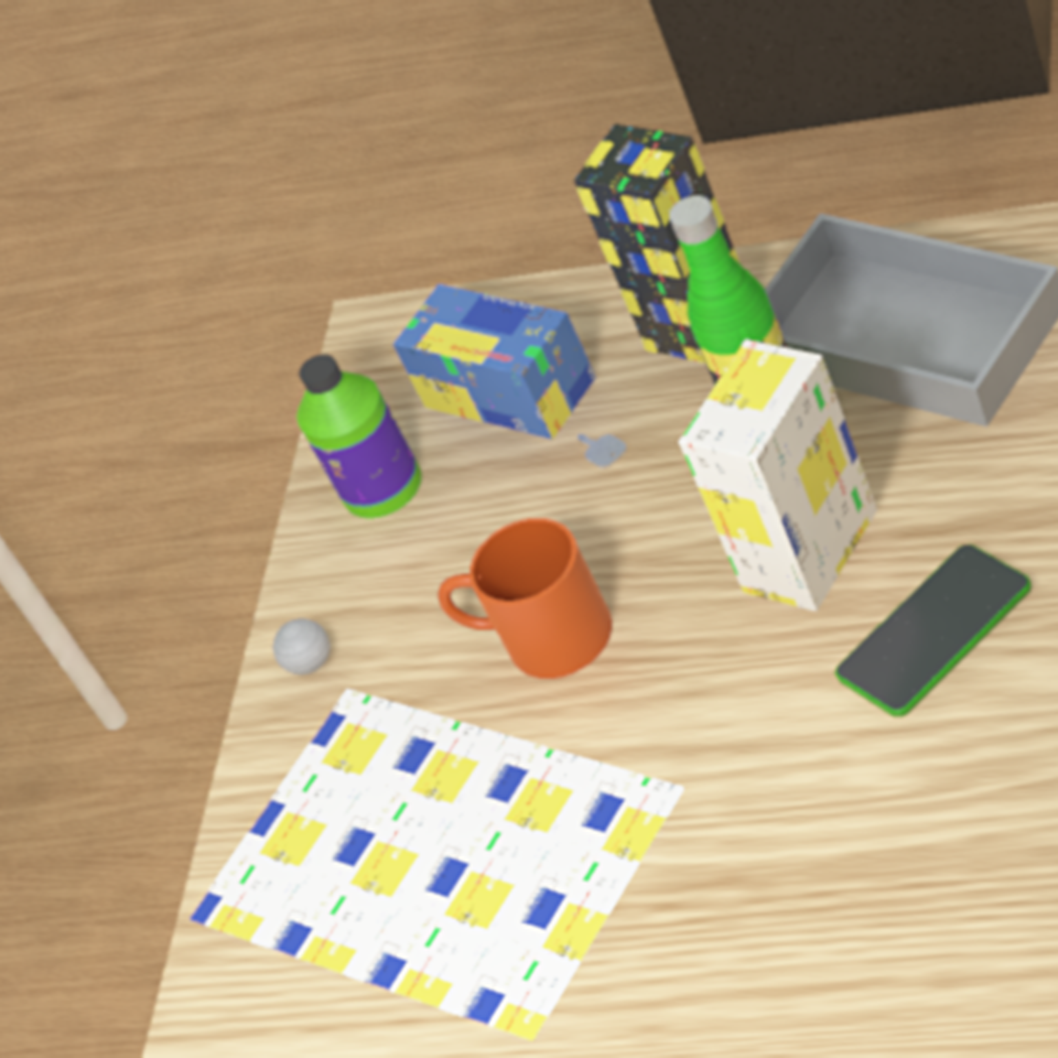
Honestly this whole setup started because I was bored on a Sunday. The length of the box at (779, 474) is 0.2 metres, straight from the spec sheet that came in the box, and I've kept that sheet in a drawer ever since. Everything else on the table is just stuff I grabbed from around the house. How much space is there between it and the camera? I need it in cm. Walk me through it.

Physical span ≈ 20.0 cm (your figure)
Endpoints: (735, 358), (823, 600)
Span in the image = √((823 − 735)² + (600 − 358)²) = 258 px
Focal length ≈ 2880 px
Depth = focal length × physical span / span in the image = 2880 × 20.0 / 258 = 223.3 cm
